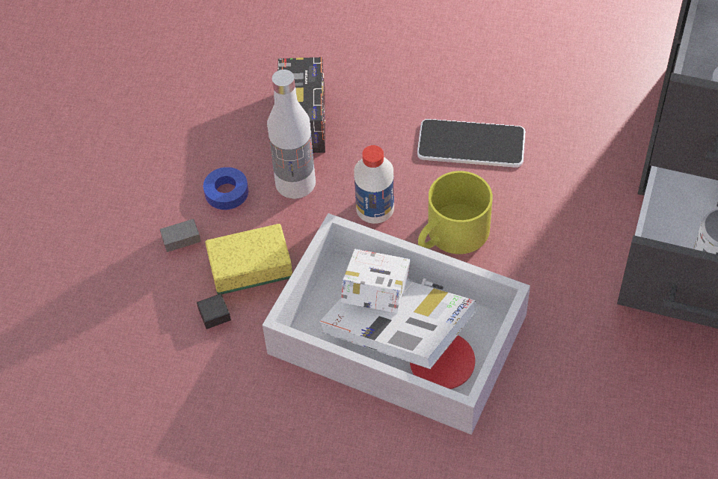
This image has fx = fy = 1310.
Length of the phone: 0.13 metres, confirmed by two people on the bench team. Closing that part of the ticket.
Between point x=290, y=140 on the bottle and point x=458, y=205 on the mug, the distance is 0.22 metres.
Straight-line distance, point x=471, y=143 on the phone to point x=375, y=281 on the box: 0.28 metres.
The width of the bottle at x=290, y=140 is 0.05 metres.
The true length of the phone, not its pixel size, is 0.13 metres.
